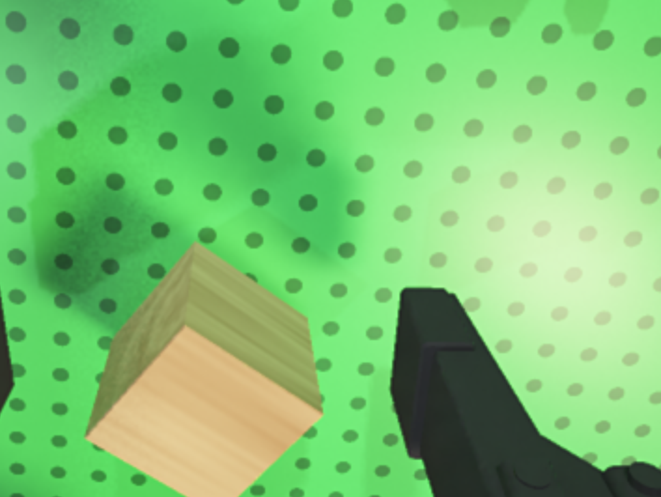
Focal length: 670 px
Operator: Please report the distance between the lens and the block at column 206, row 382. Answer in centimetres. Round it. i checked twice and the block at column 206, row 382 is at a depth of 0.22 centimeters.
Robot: It looks closer to 13 centimeters, so I'd double-check that 0.22 centimeters.
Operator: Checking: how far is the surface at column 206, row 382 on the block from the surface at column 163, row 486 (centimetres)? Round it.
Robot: 8 centimeters.
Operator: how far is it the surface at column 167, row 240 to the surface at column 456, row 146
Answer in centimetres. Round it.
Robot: 7 centimeters.
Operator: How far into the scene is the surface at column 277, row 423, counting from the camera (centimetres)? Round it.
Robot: 14 centimeters.
